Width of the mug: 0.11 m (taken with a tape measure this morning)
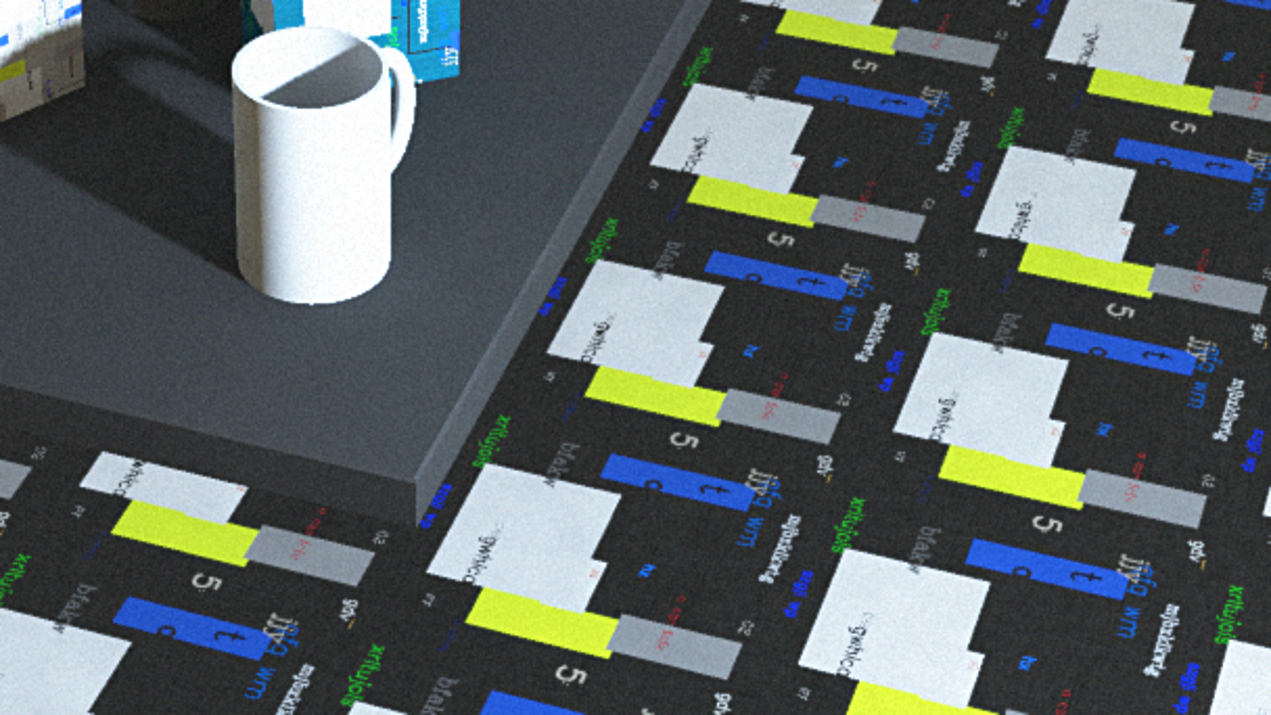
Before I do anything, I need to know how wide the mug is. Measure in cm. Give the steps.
Actual size ≈ 11.0 cm, as given
So the width is 11.0 cm.
